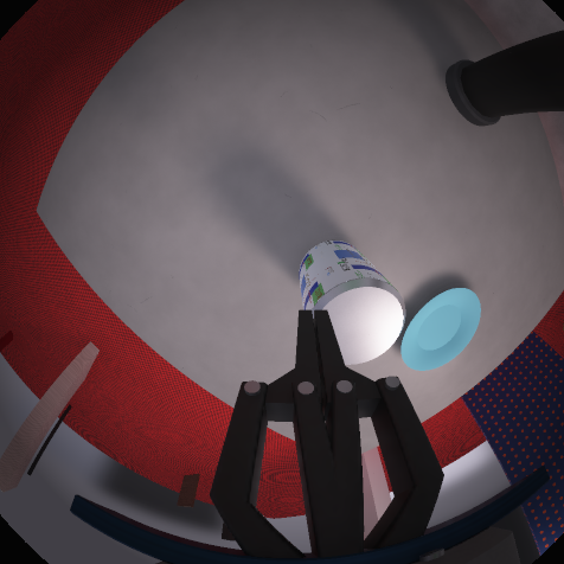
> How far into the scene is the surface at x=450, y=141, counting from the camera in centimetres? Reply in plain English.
18.4 centimetres or so.
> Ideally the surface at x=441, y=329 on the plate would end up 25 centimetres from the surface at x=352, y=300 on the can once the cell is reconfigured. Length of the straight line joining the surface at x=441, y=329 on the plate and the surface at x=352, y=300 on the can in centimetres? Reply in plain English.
Looks like 24.2 centimetres.
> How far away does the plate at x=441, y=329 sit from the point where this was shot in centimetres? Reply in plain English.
28.2 centimetres.
